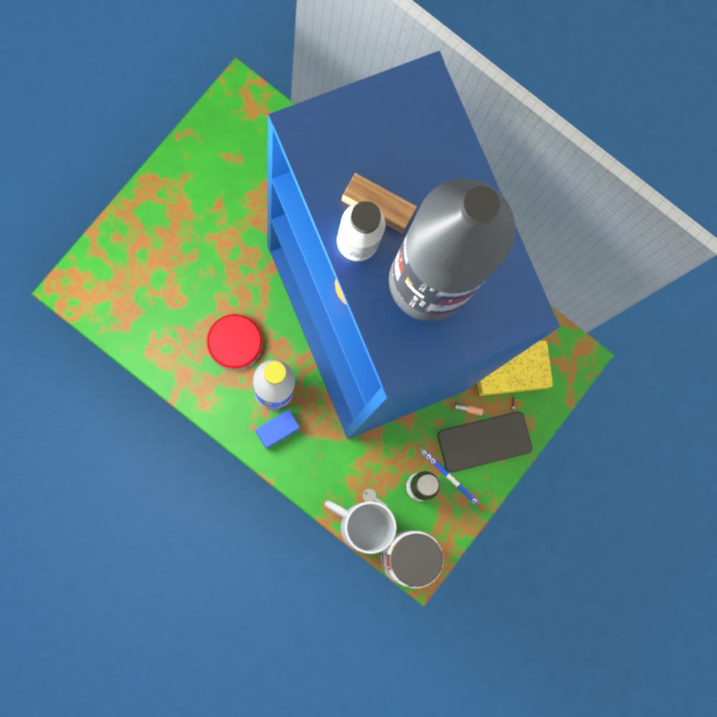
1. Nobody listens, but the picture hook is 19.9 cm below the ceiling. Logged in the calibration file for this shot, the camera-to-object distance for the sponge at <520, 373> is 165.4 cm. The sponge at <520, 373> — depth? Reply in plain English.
The z-distance from the camera to the sponge at <520, 373> is 165.4 cm.
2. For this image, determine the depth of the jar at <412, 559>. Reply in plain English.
The distance between the lens and the jar at <412, 559> is 153.3 cm.
